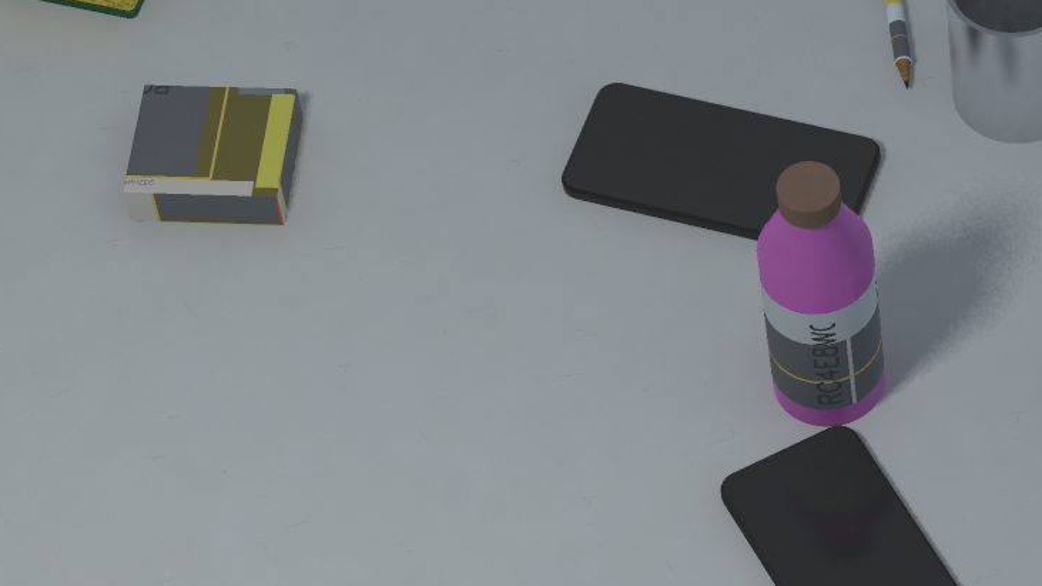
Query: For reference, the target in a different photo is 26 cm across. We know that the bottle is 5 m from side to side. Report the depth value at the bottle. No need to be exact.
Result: It's 234 cm away.
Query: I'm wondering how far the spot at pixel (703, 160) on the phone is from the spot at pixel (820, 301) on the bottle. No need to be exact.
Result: That's roughly 20 cm.
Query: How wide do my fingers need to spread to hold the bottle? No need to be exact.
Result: I think there's been a mix-up: it looks like 5 cm, not 5 m.
